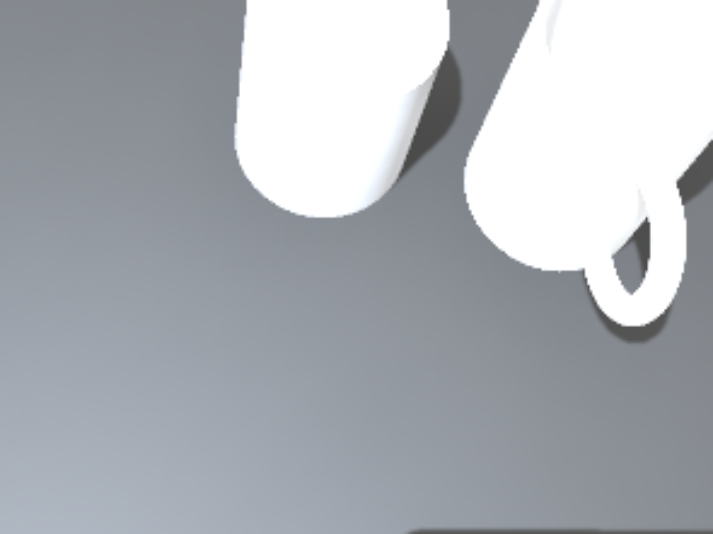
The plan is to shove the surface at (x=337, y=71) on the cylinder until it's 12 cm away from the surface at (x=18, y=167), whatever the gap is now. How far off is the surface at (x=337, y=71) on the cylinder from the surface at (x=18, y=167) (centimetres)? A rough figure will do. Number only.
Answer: 13
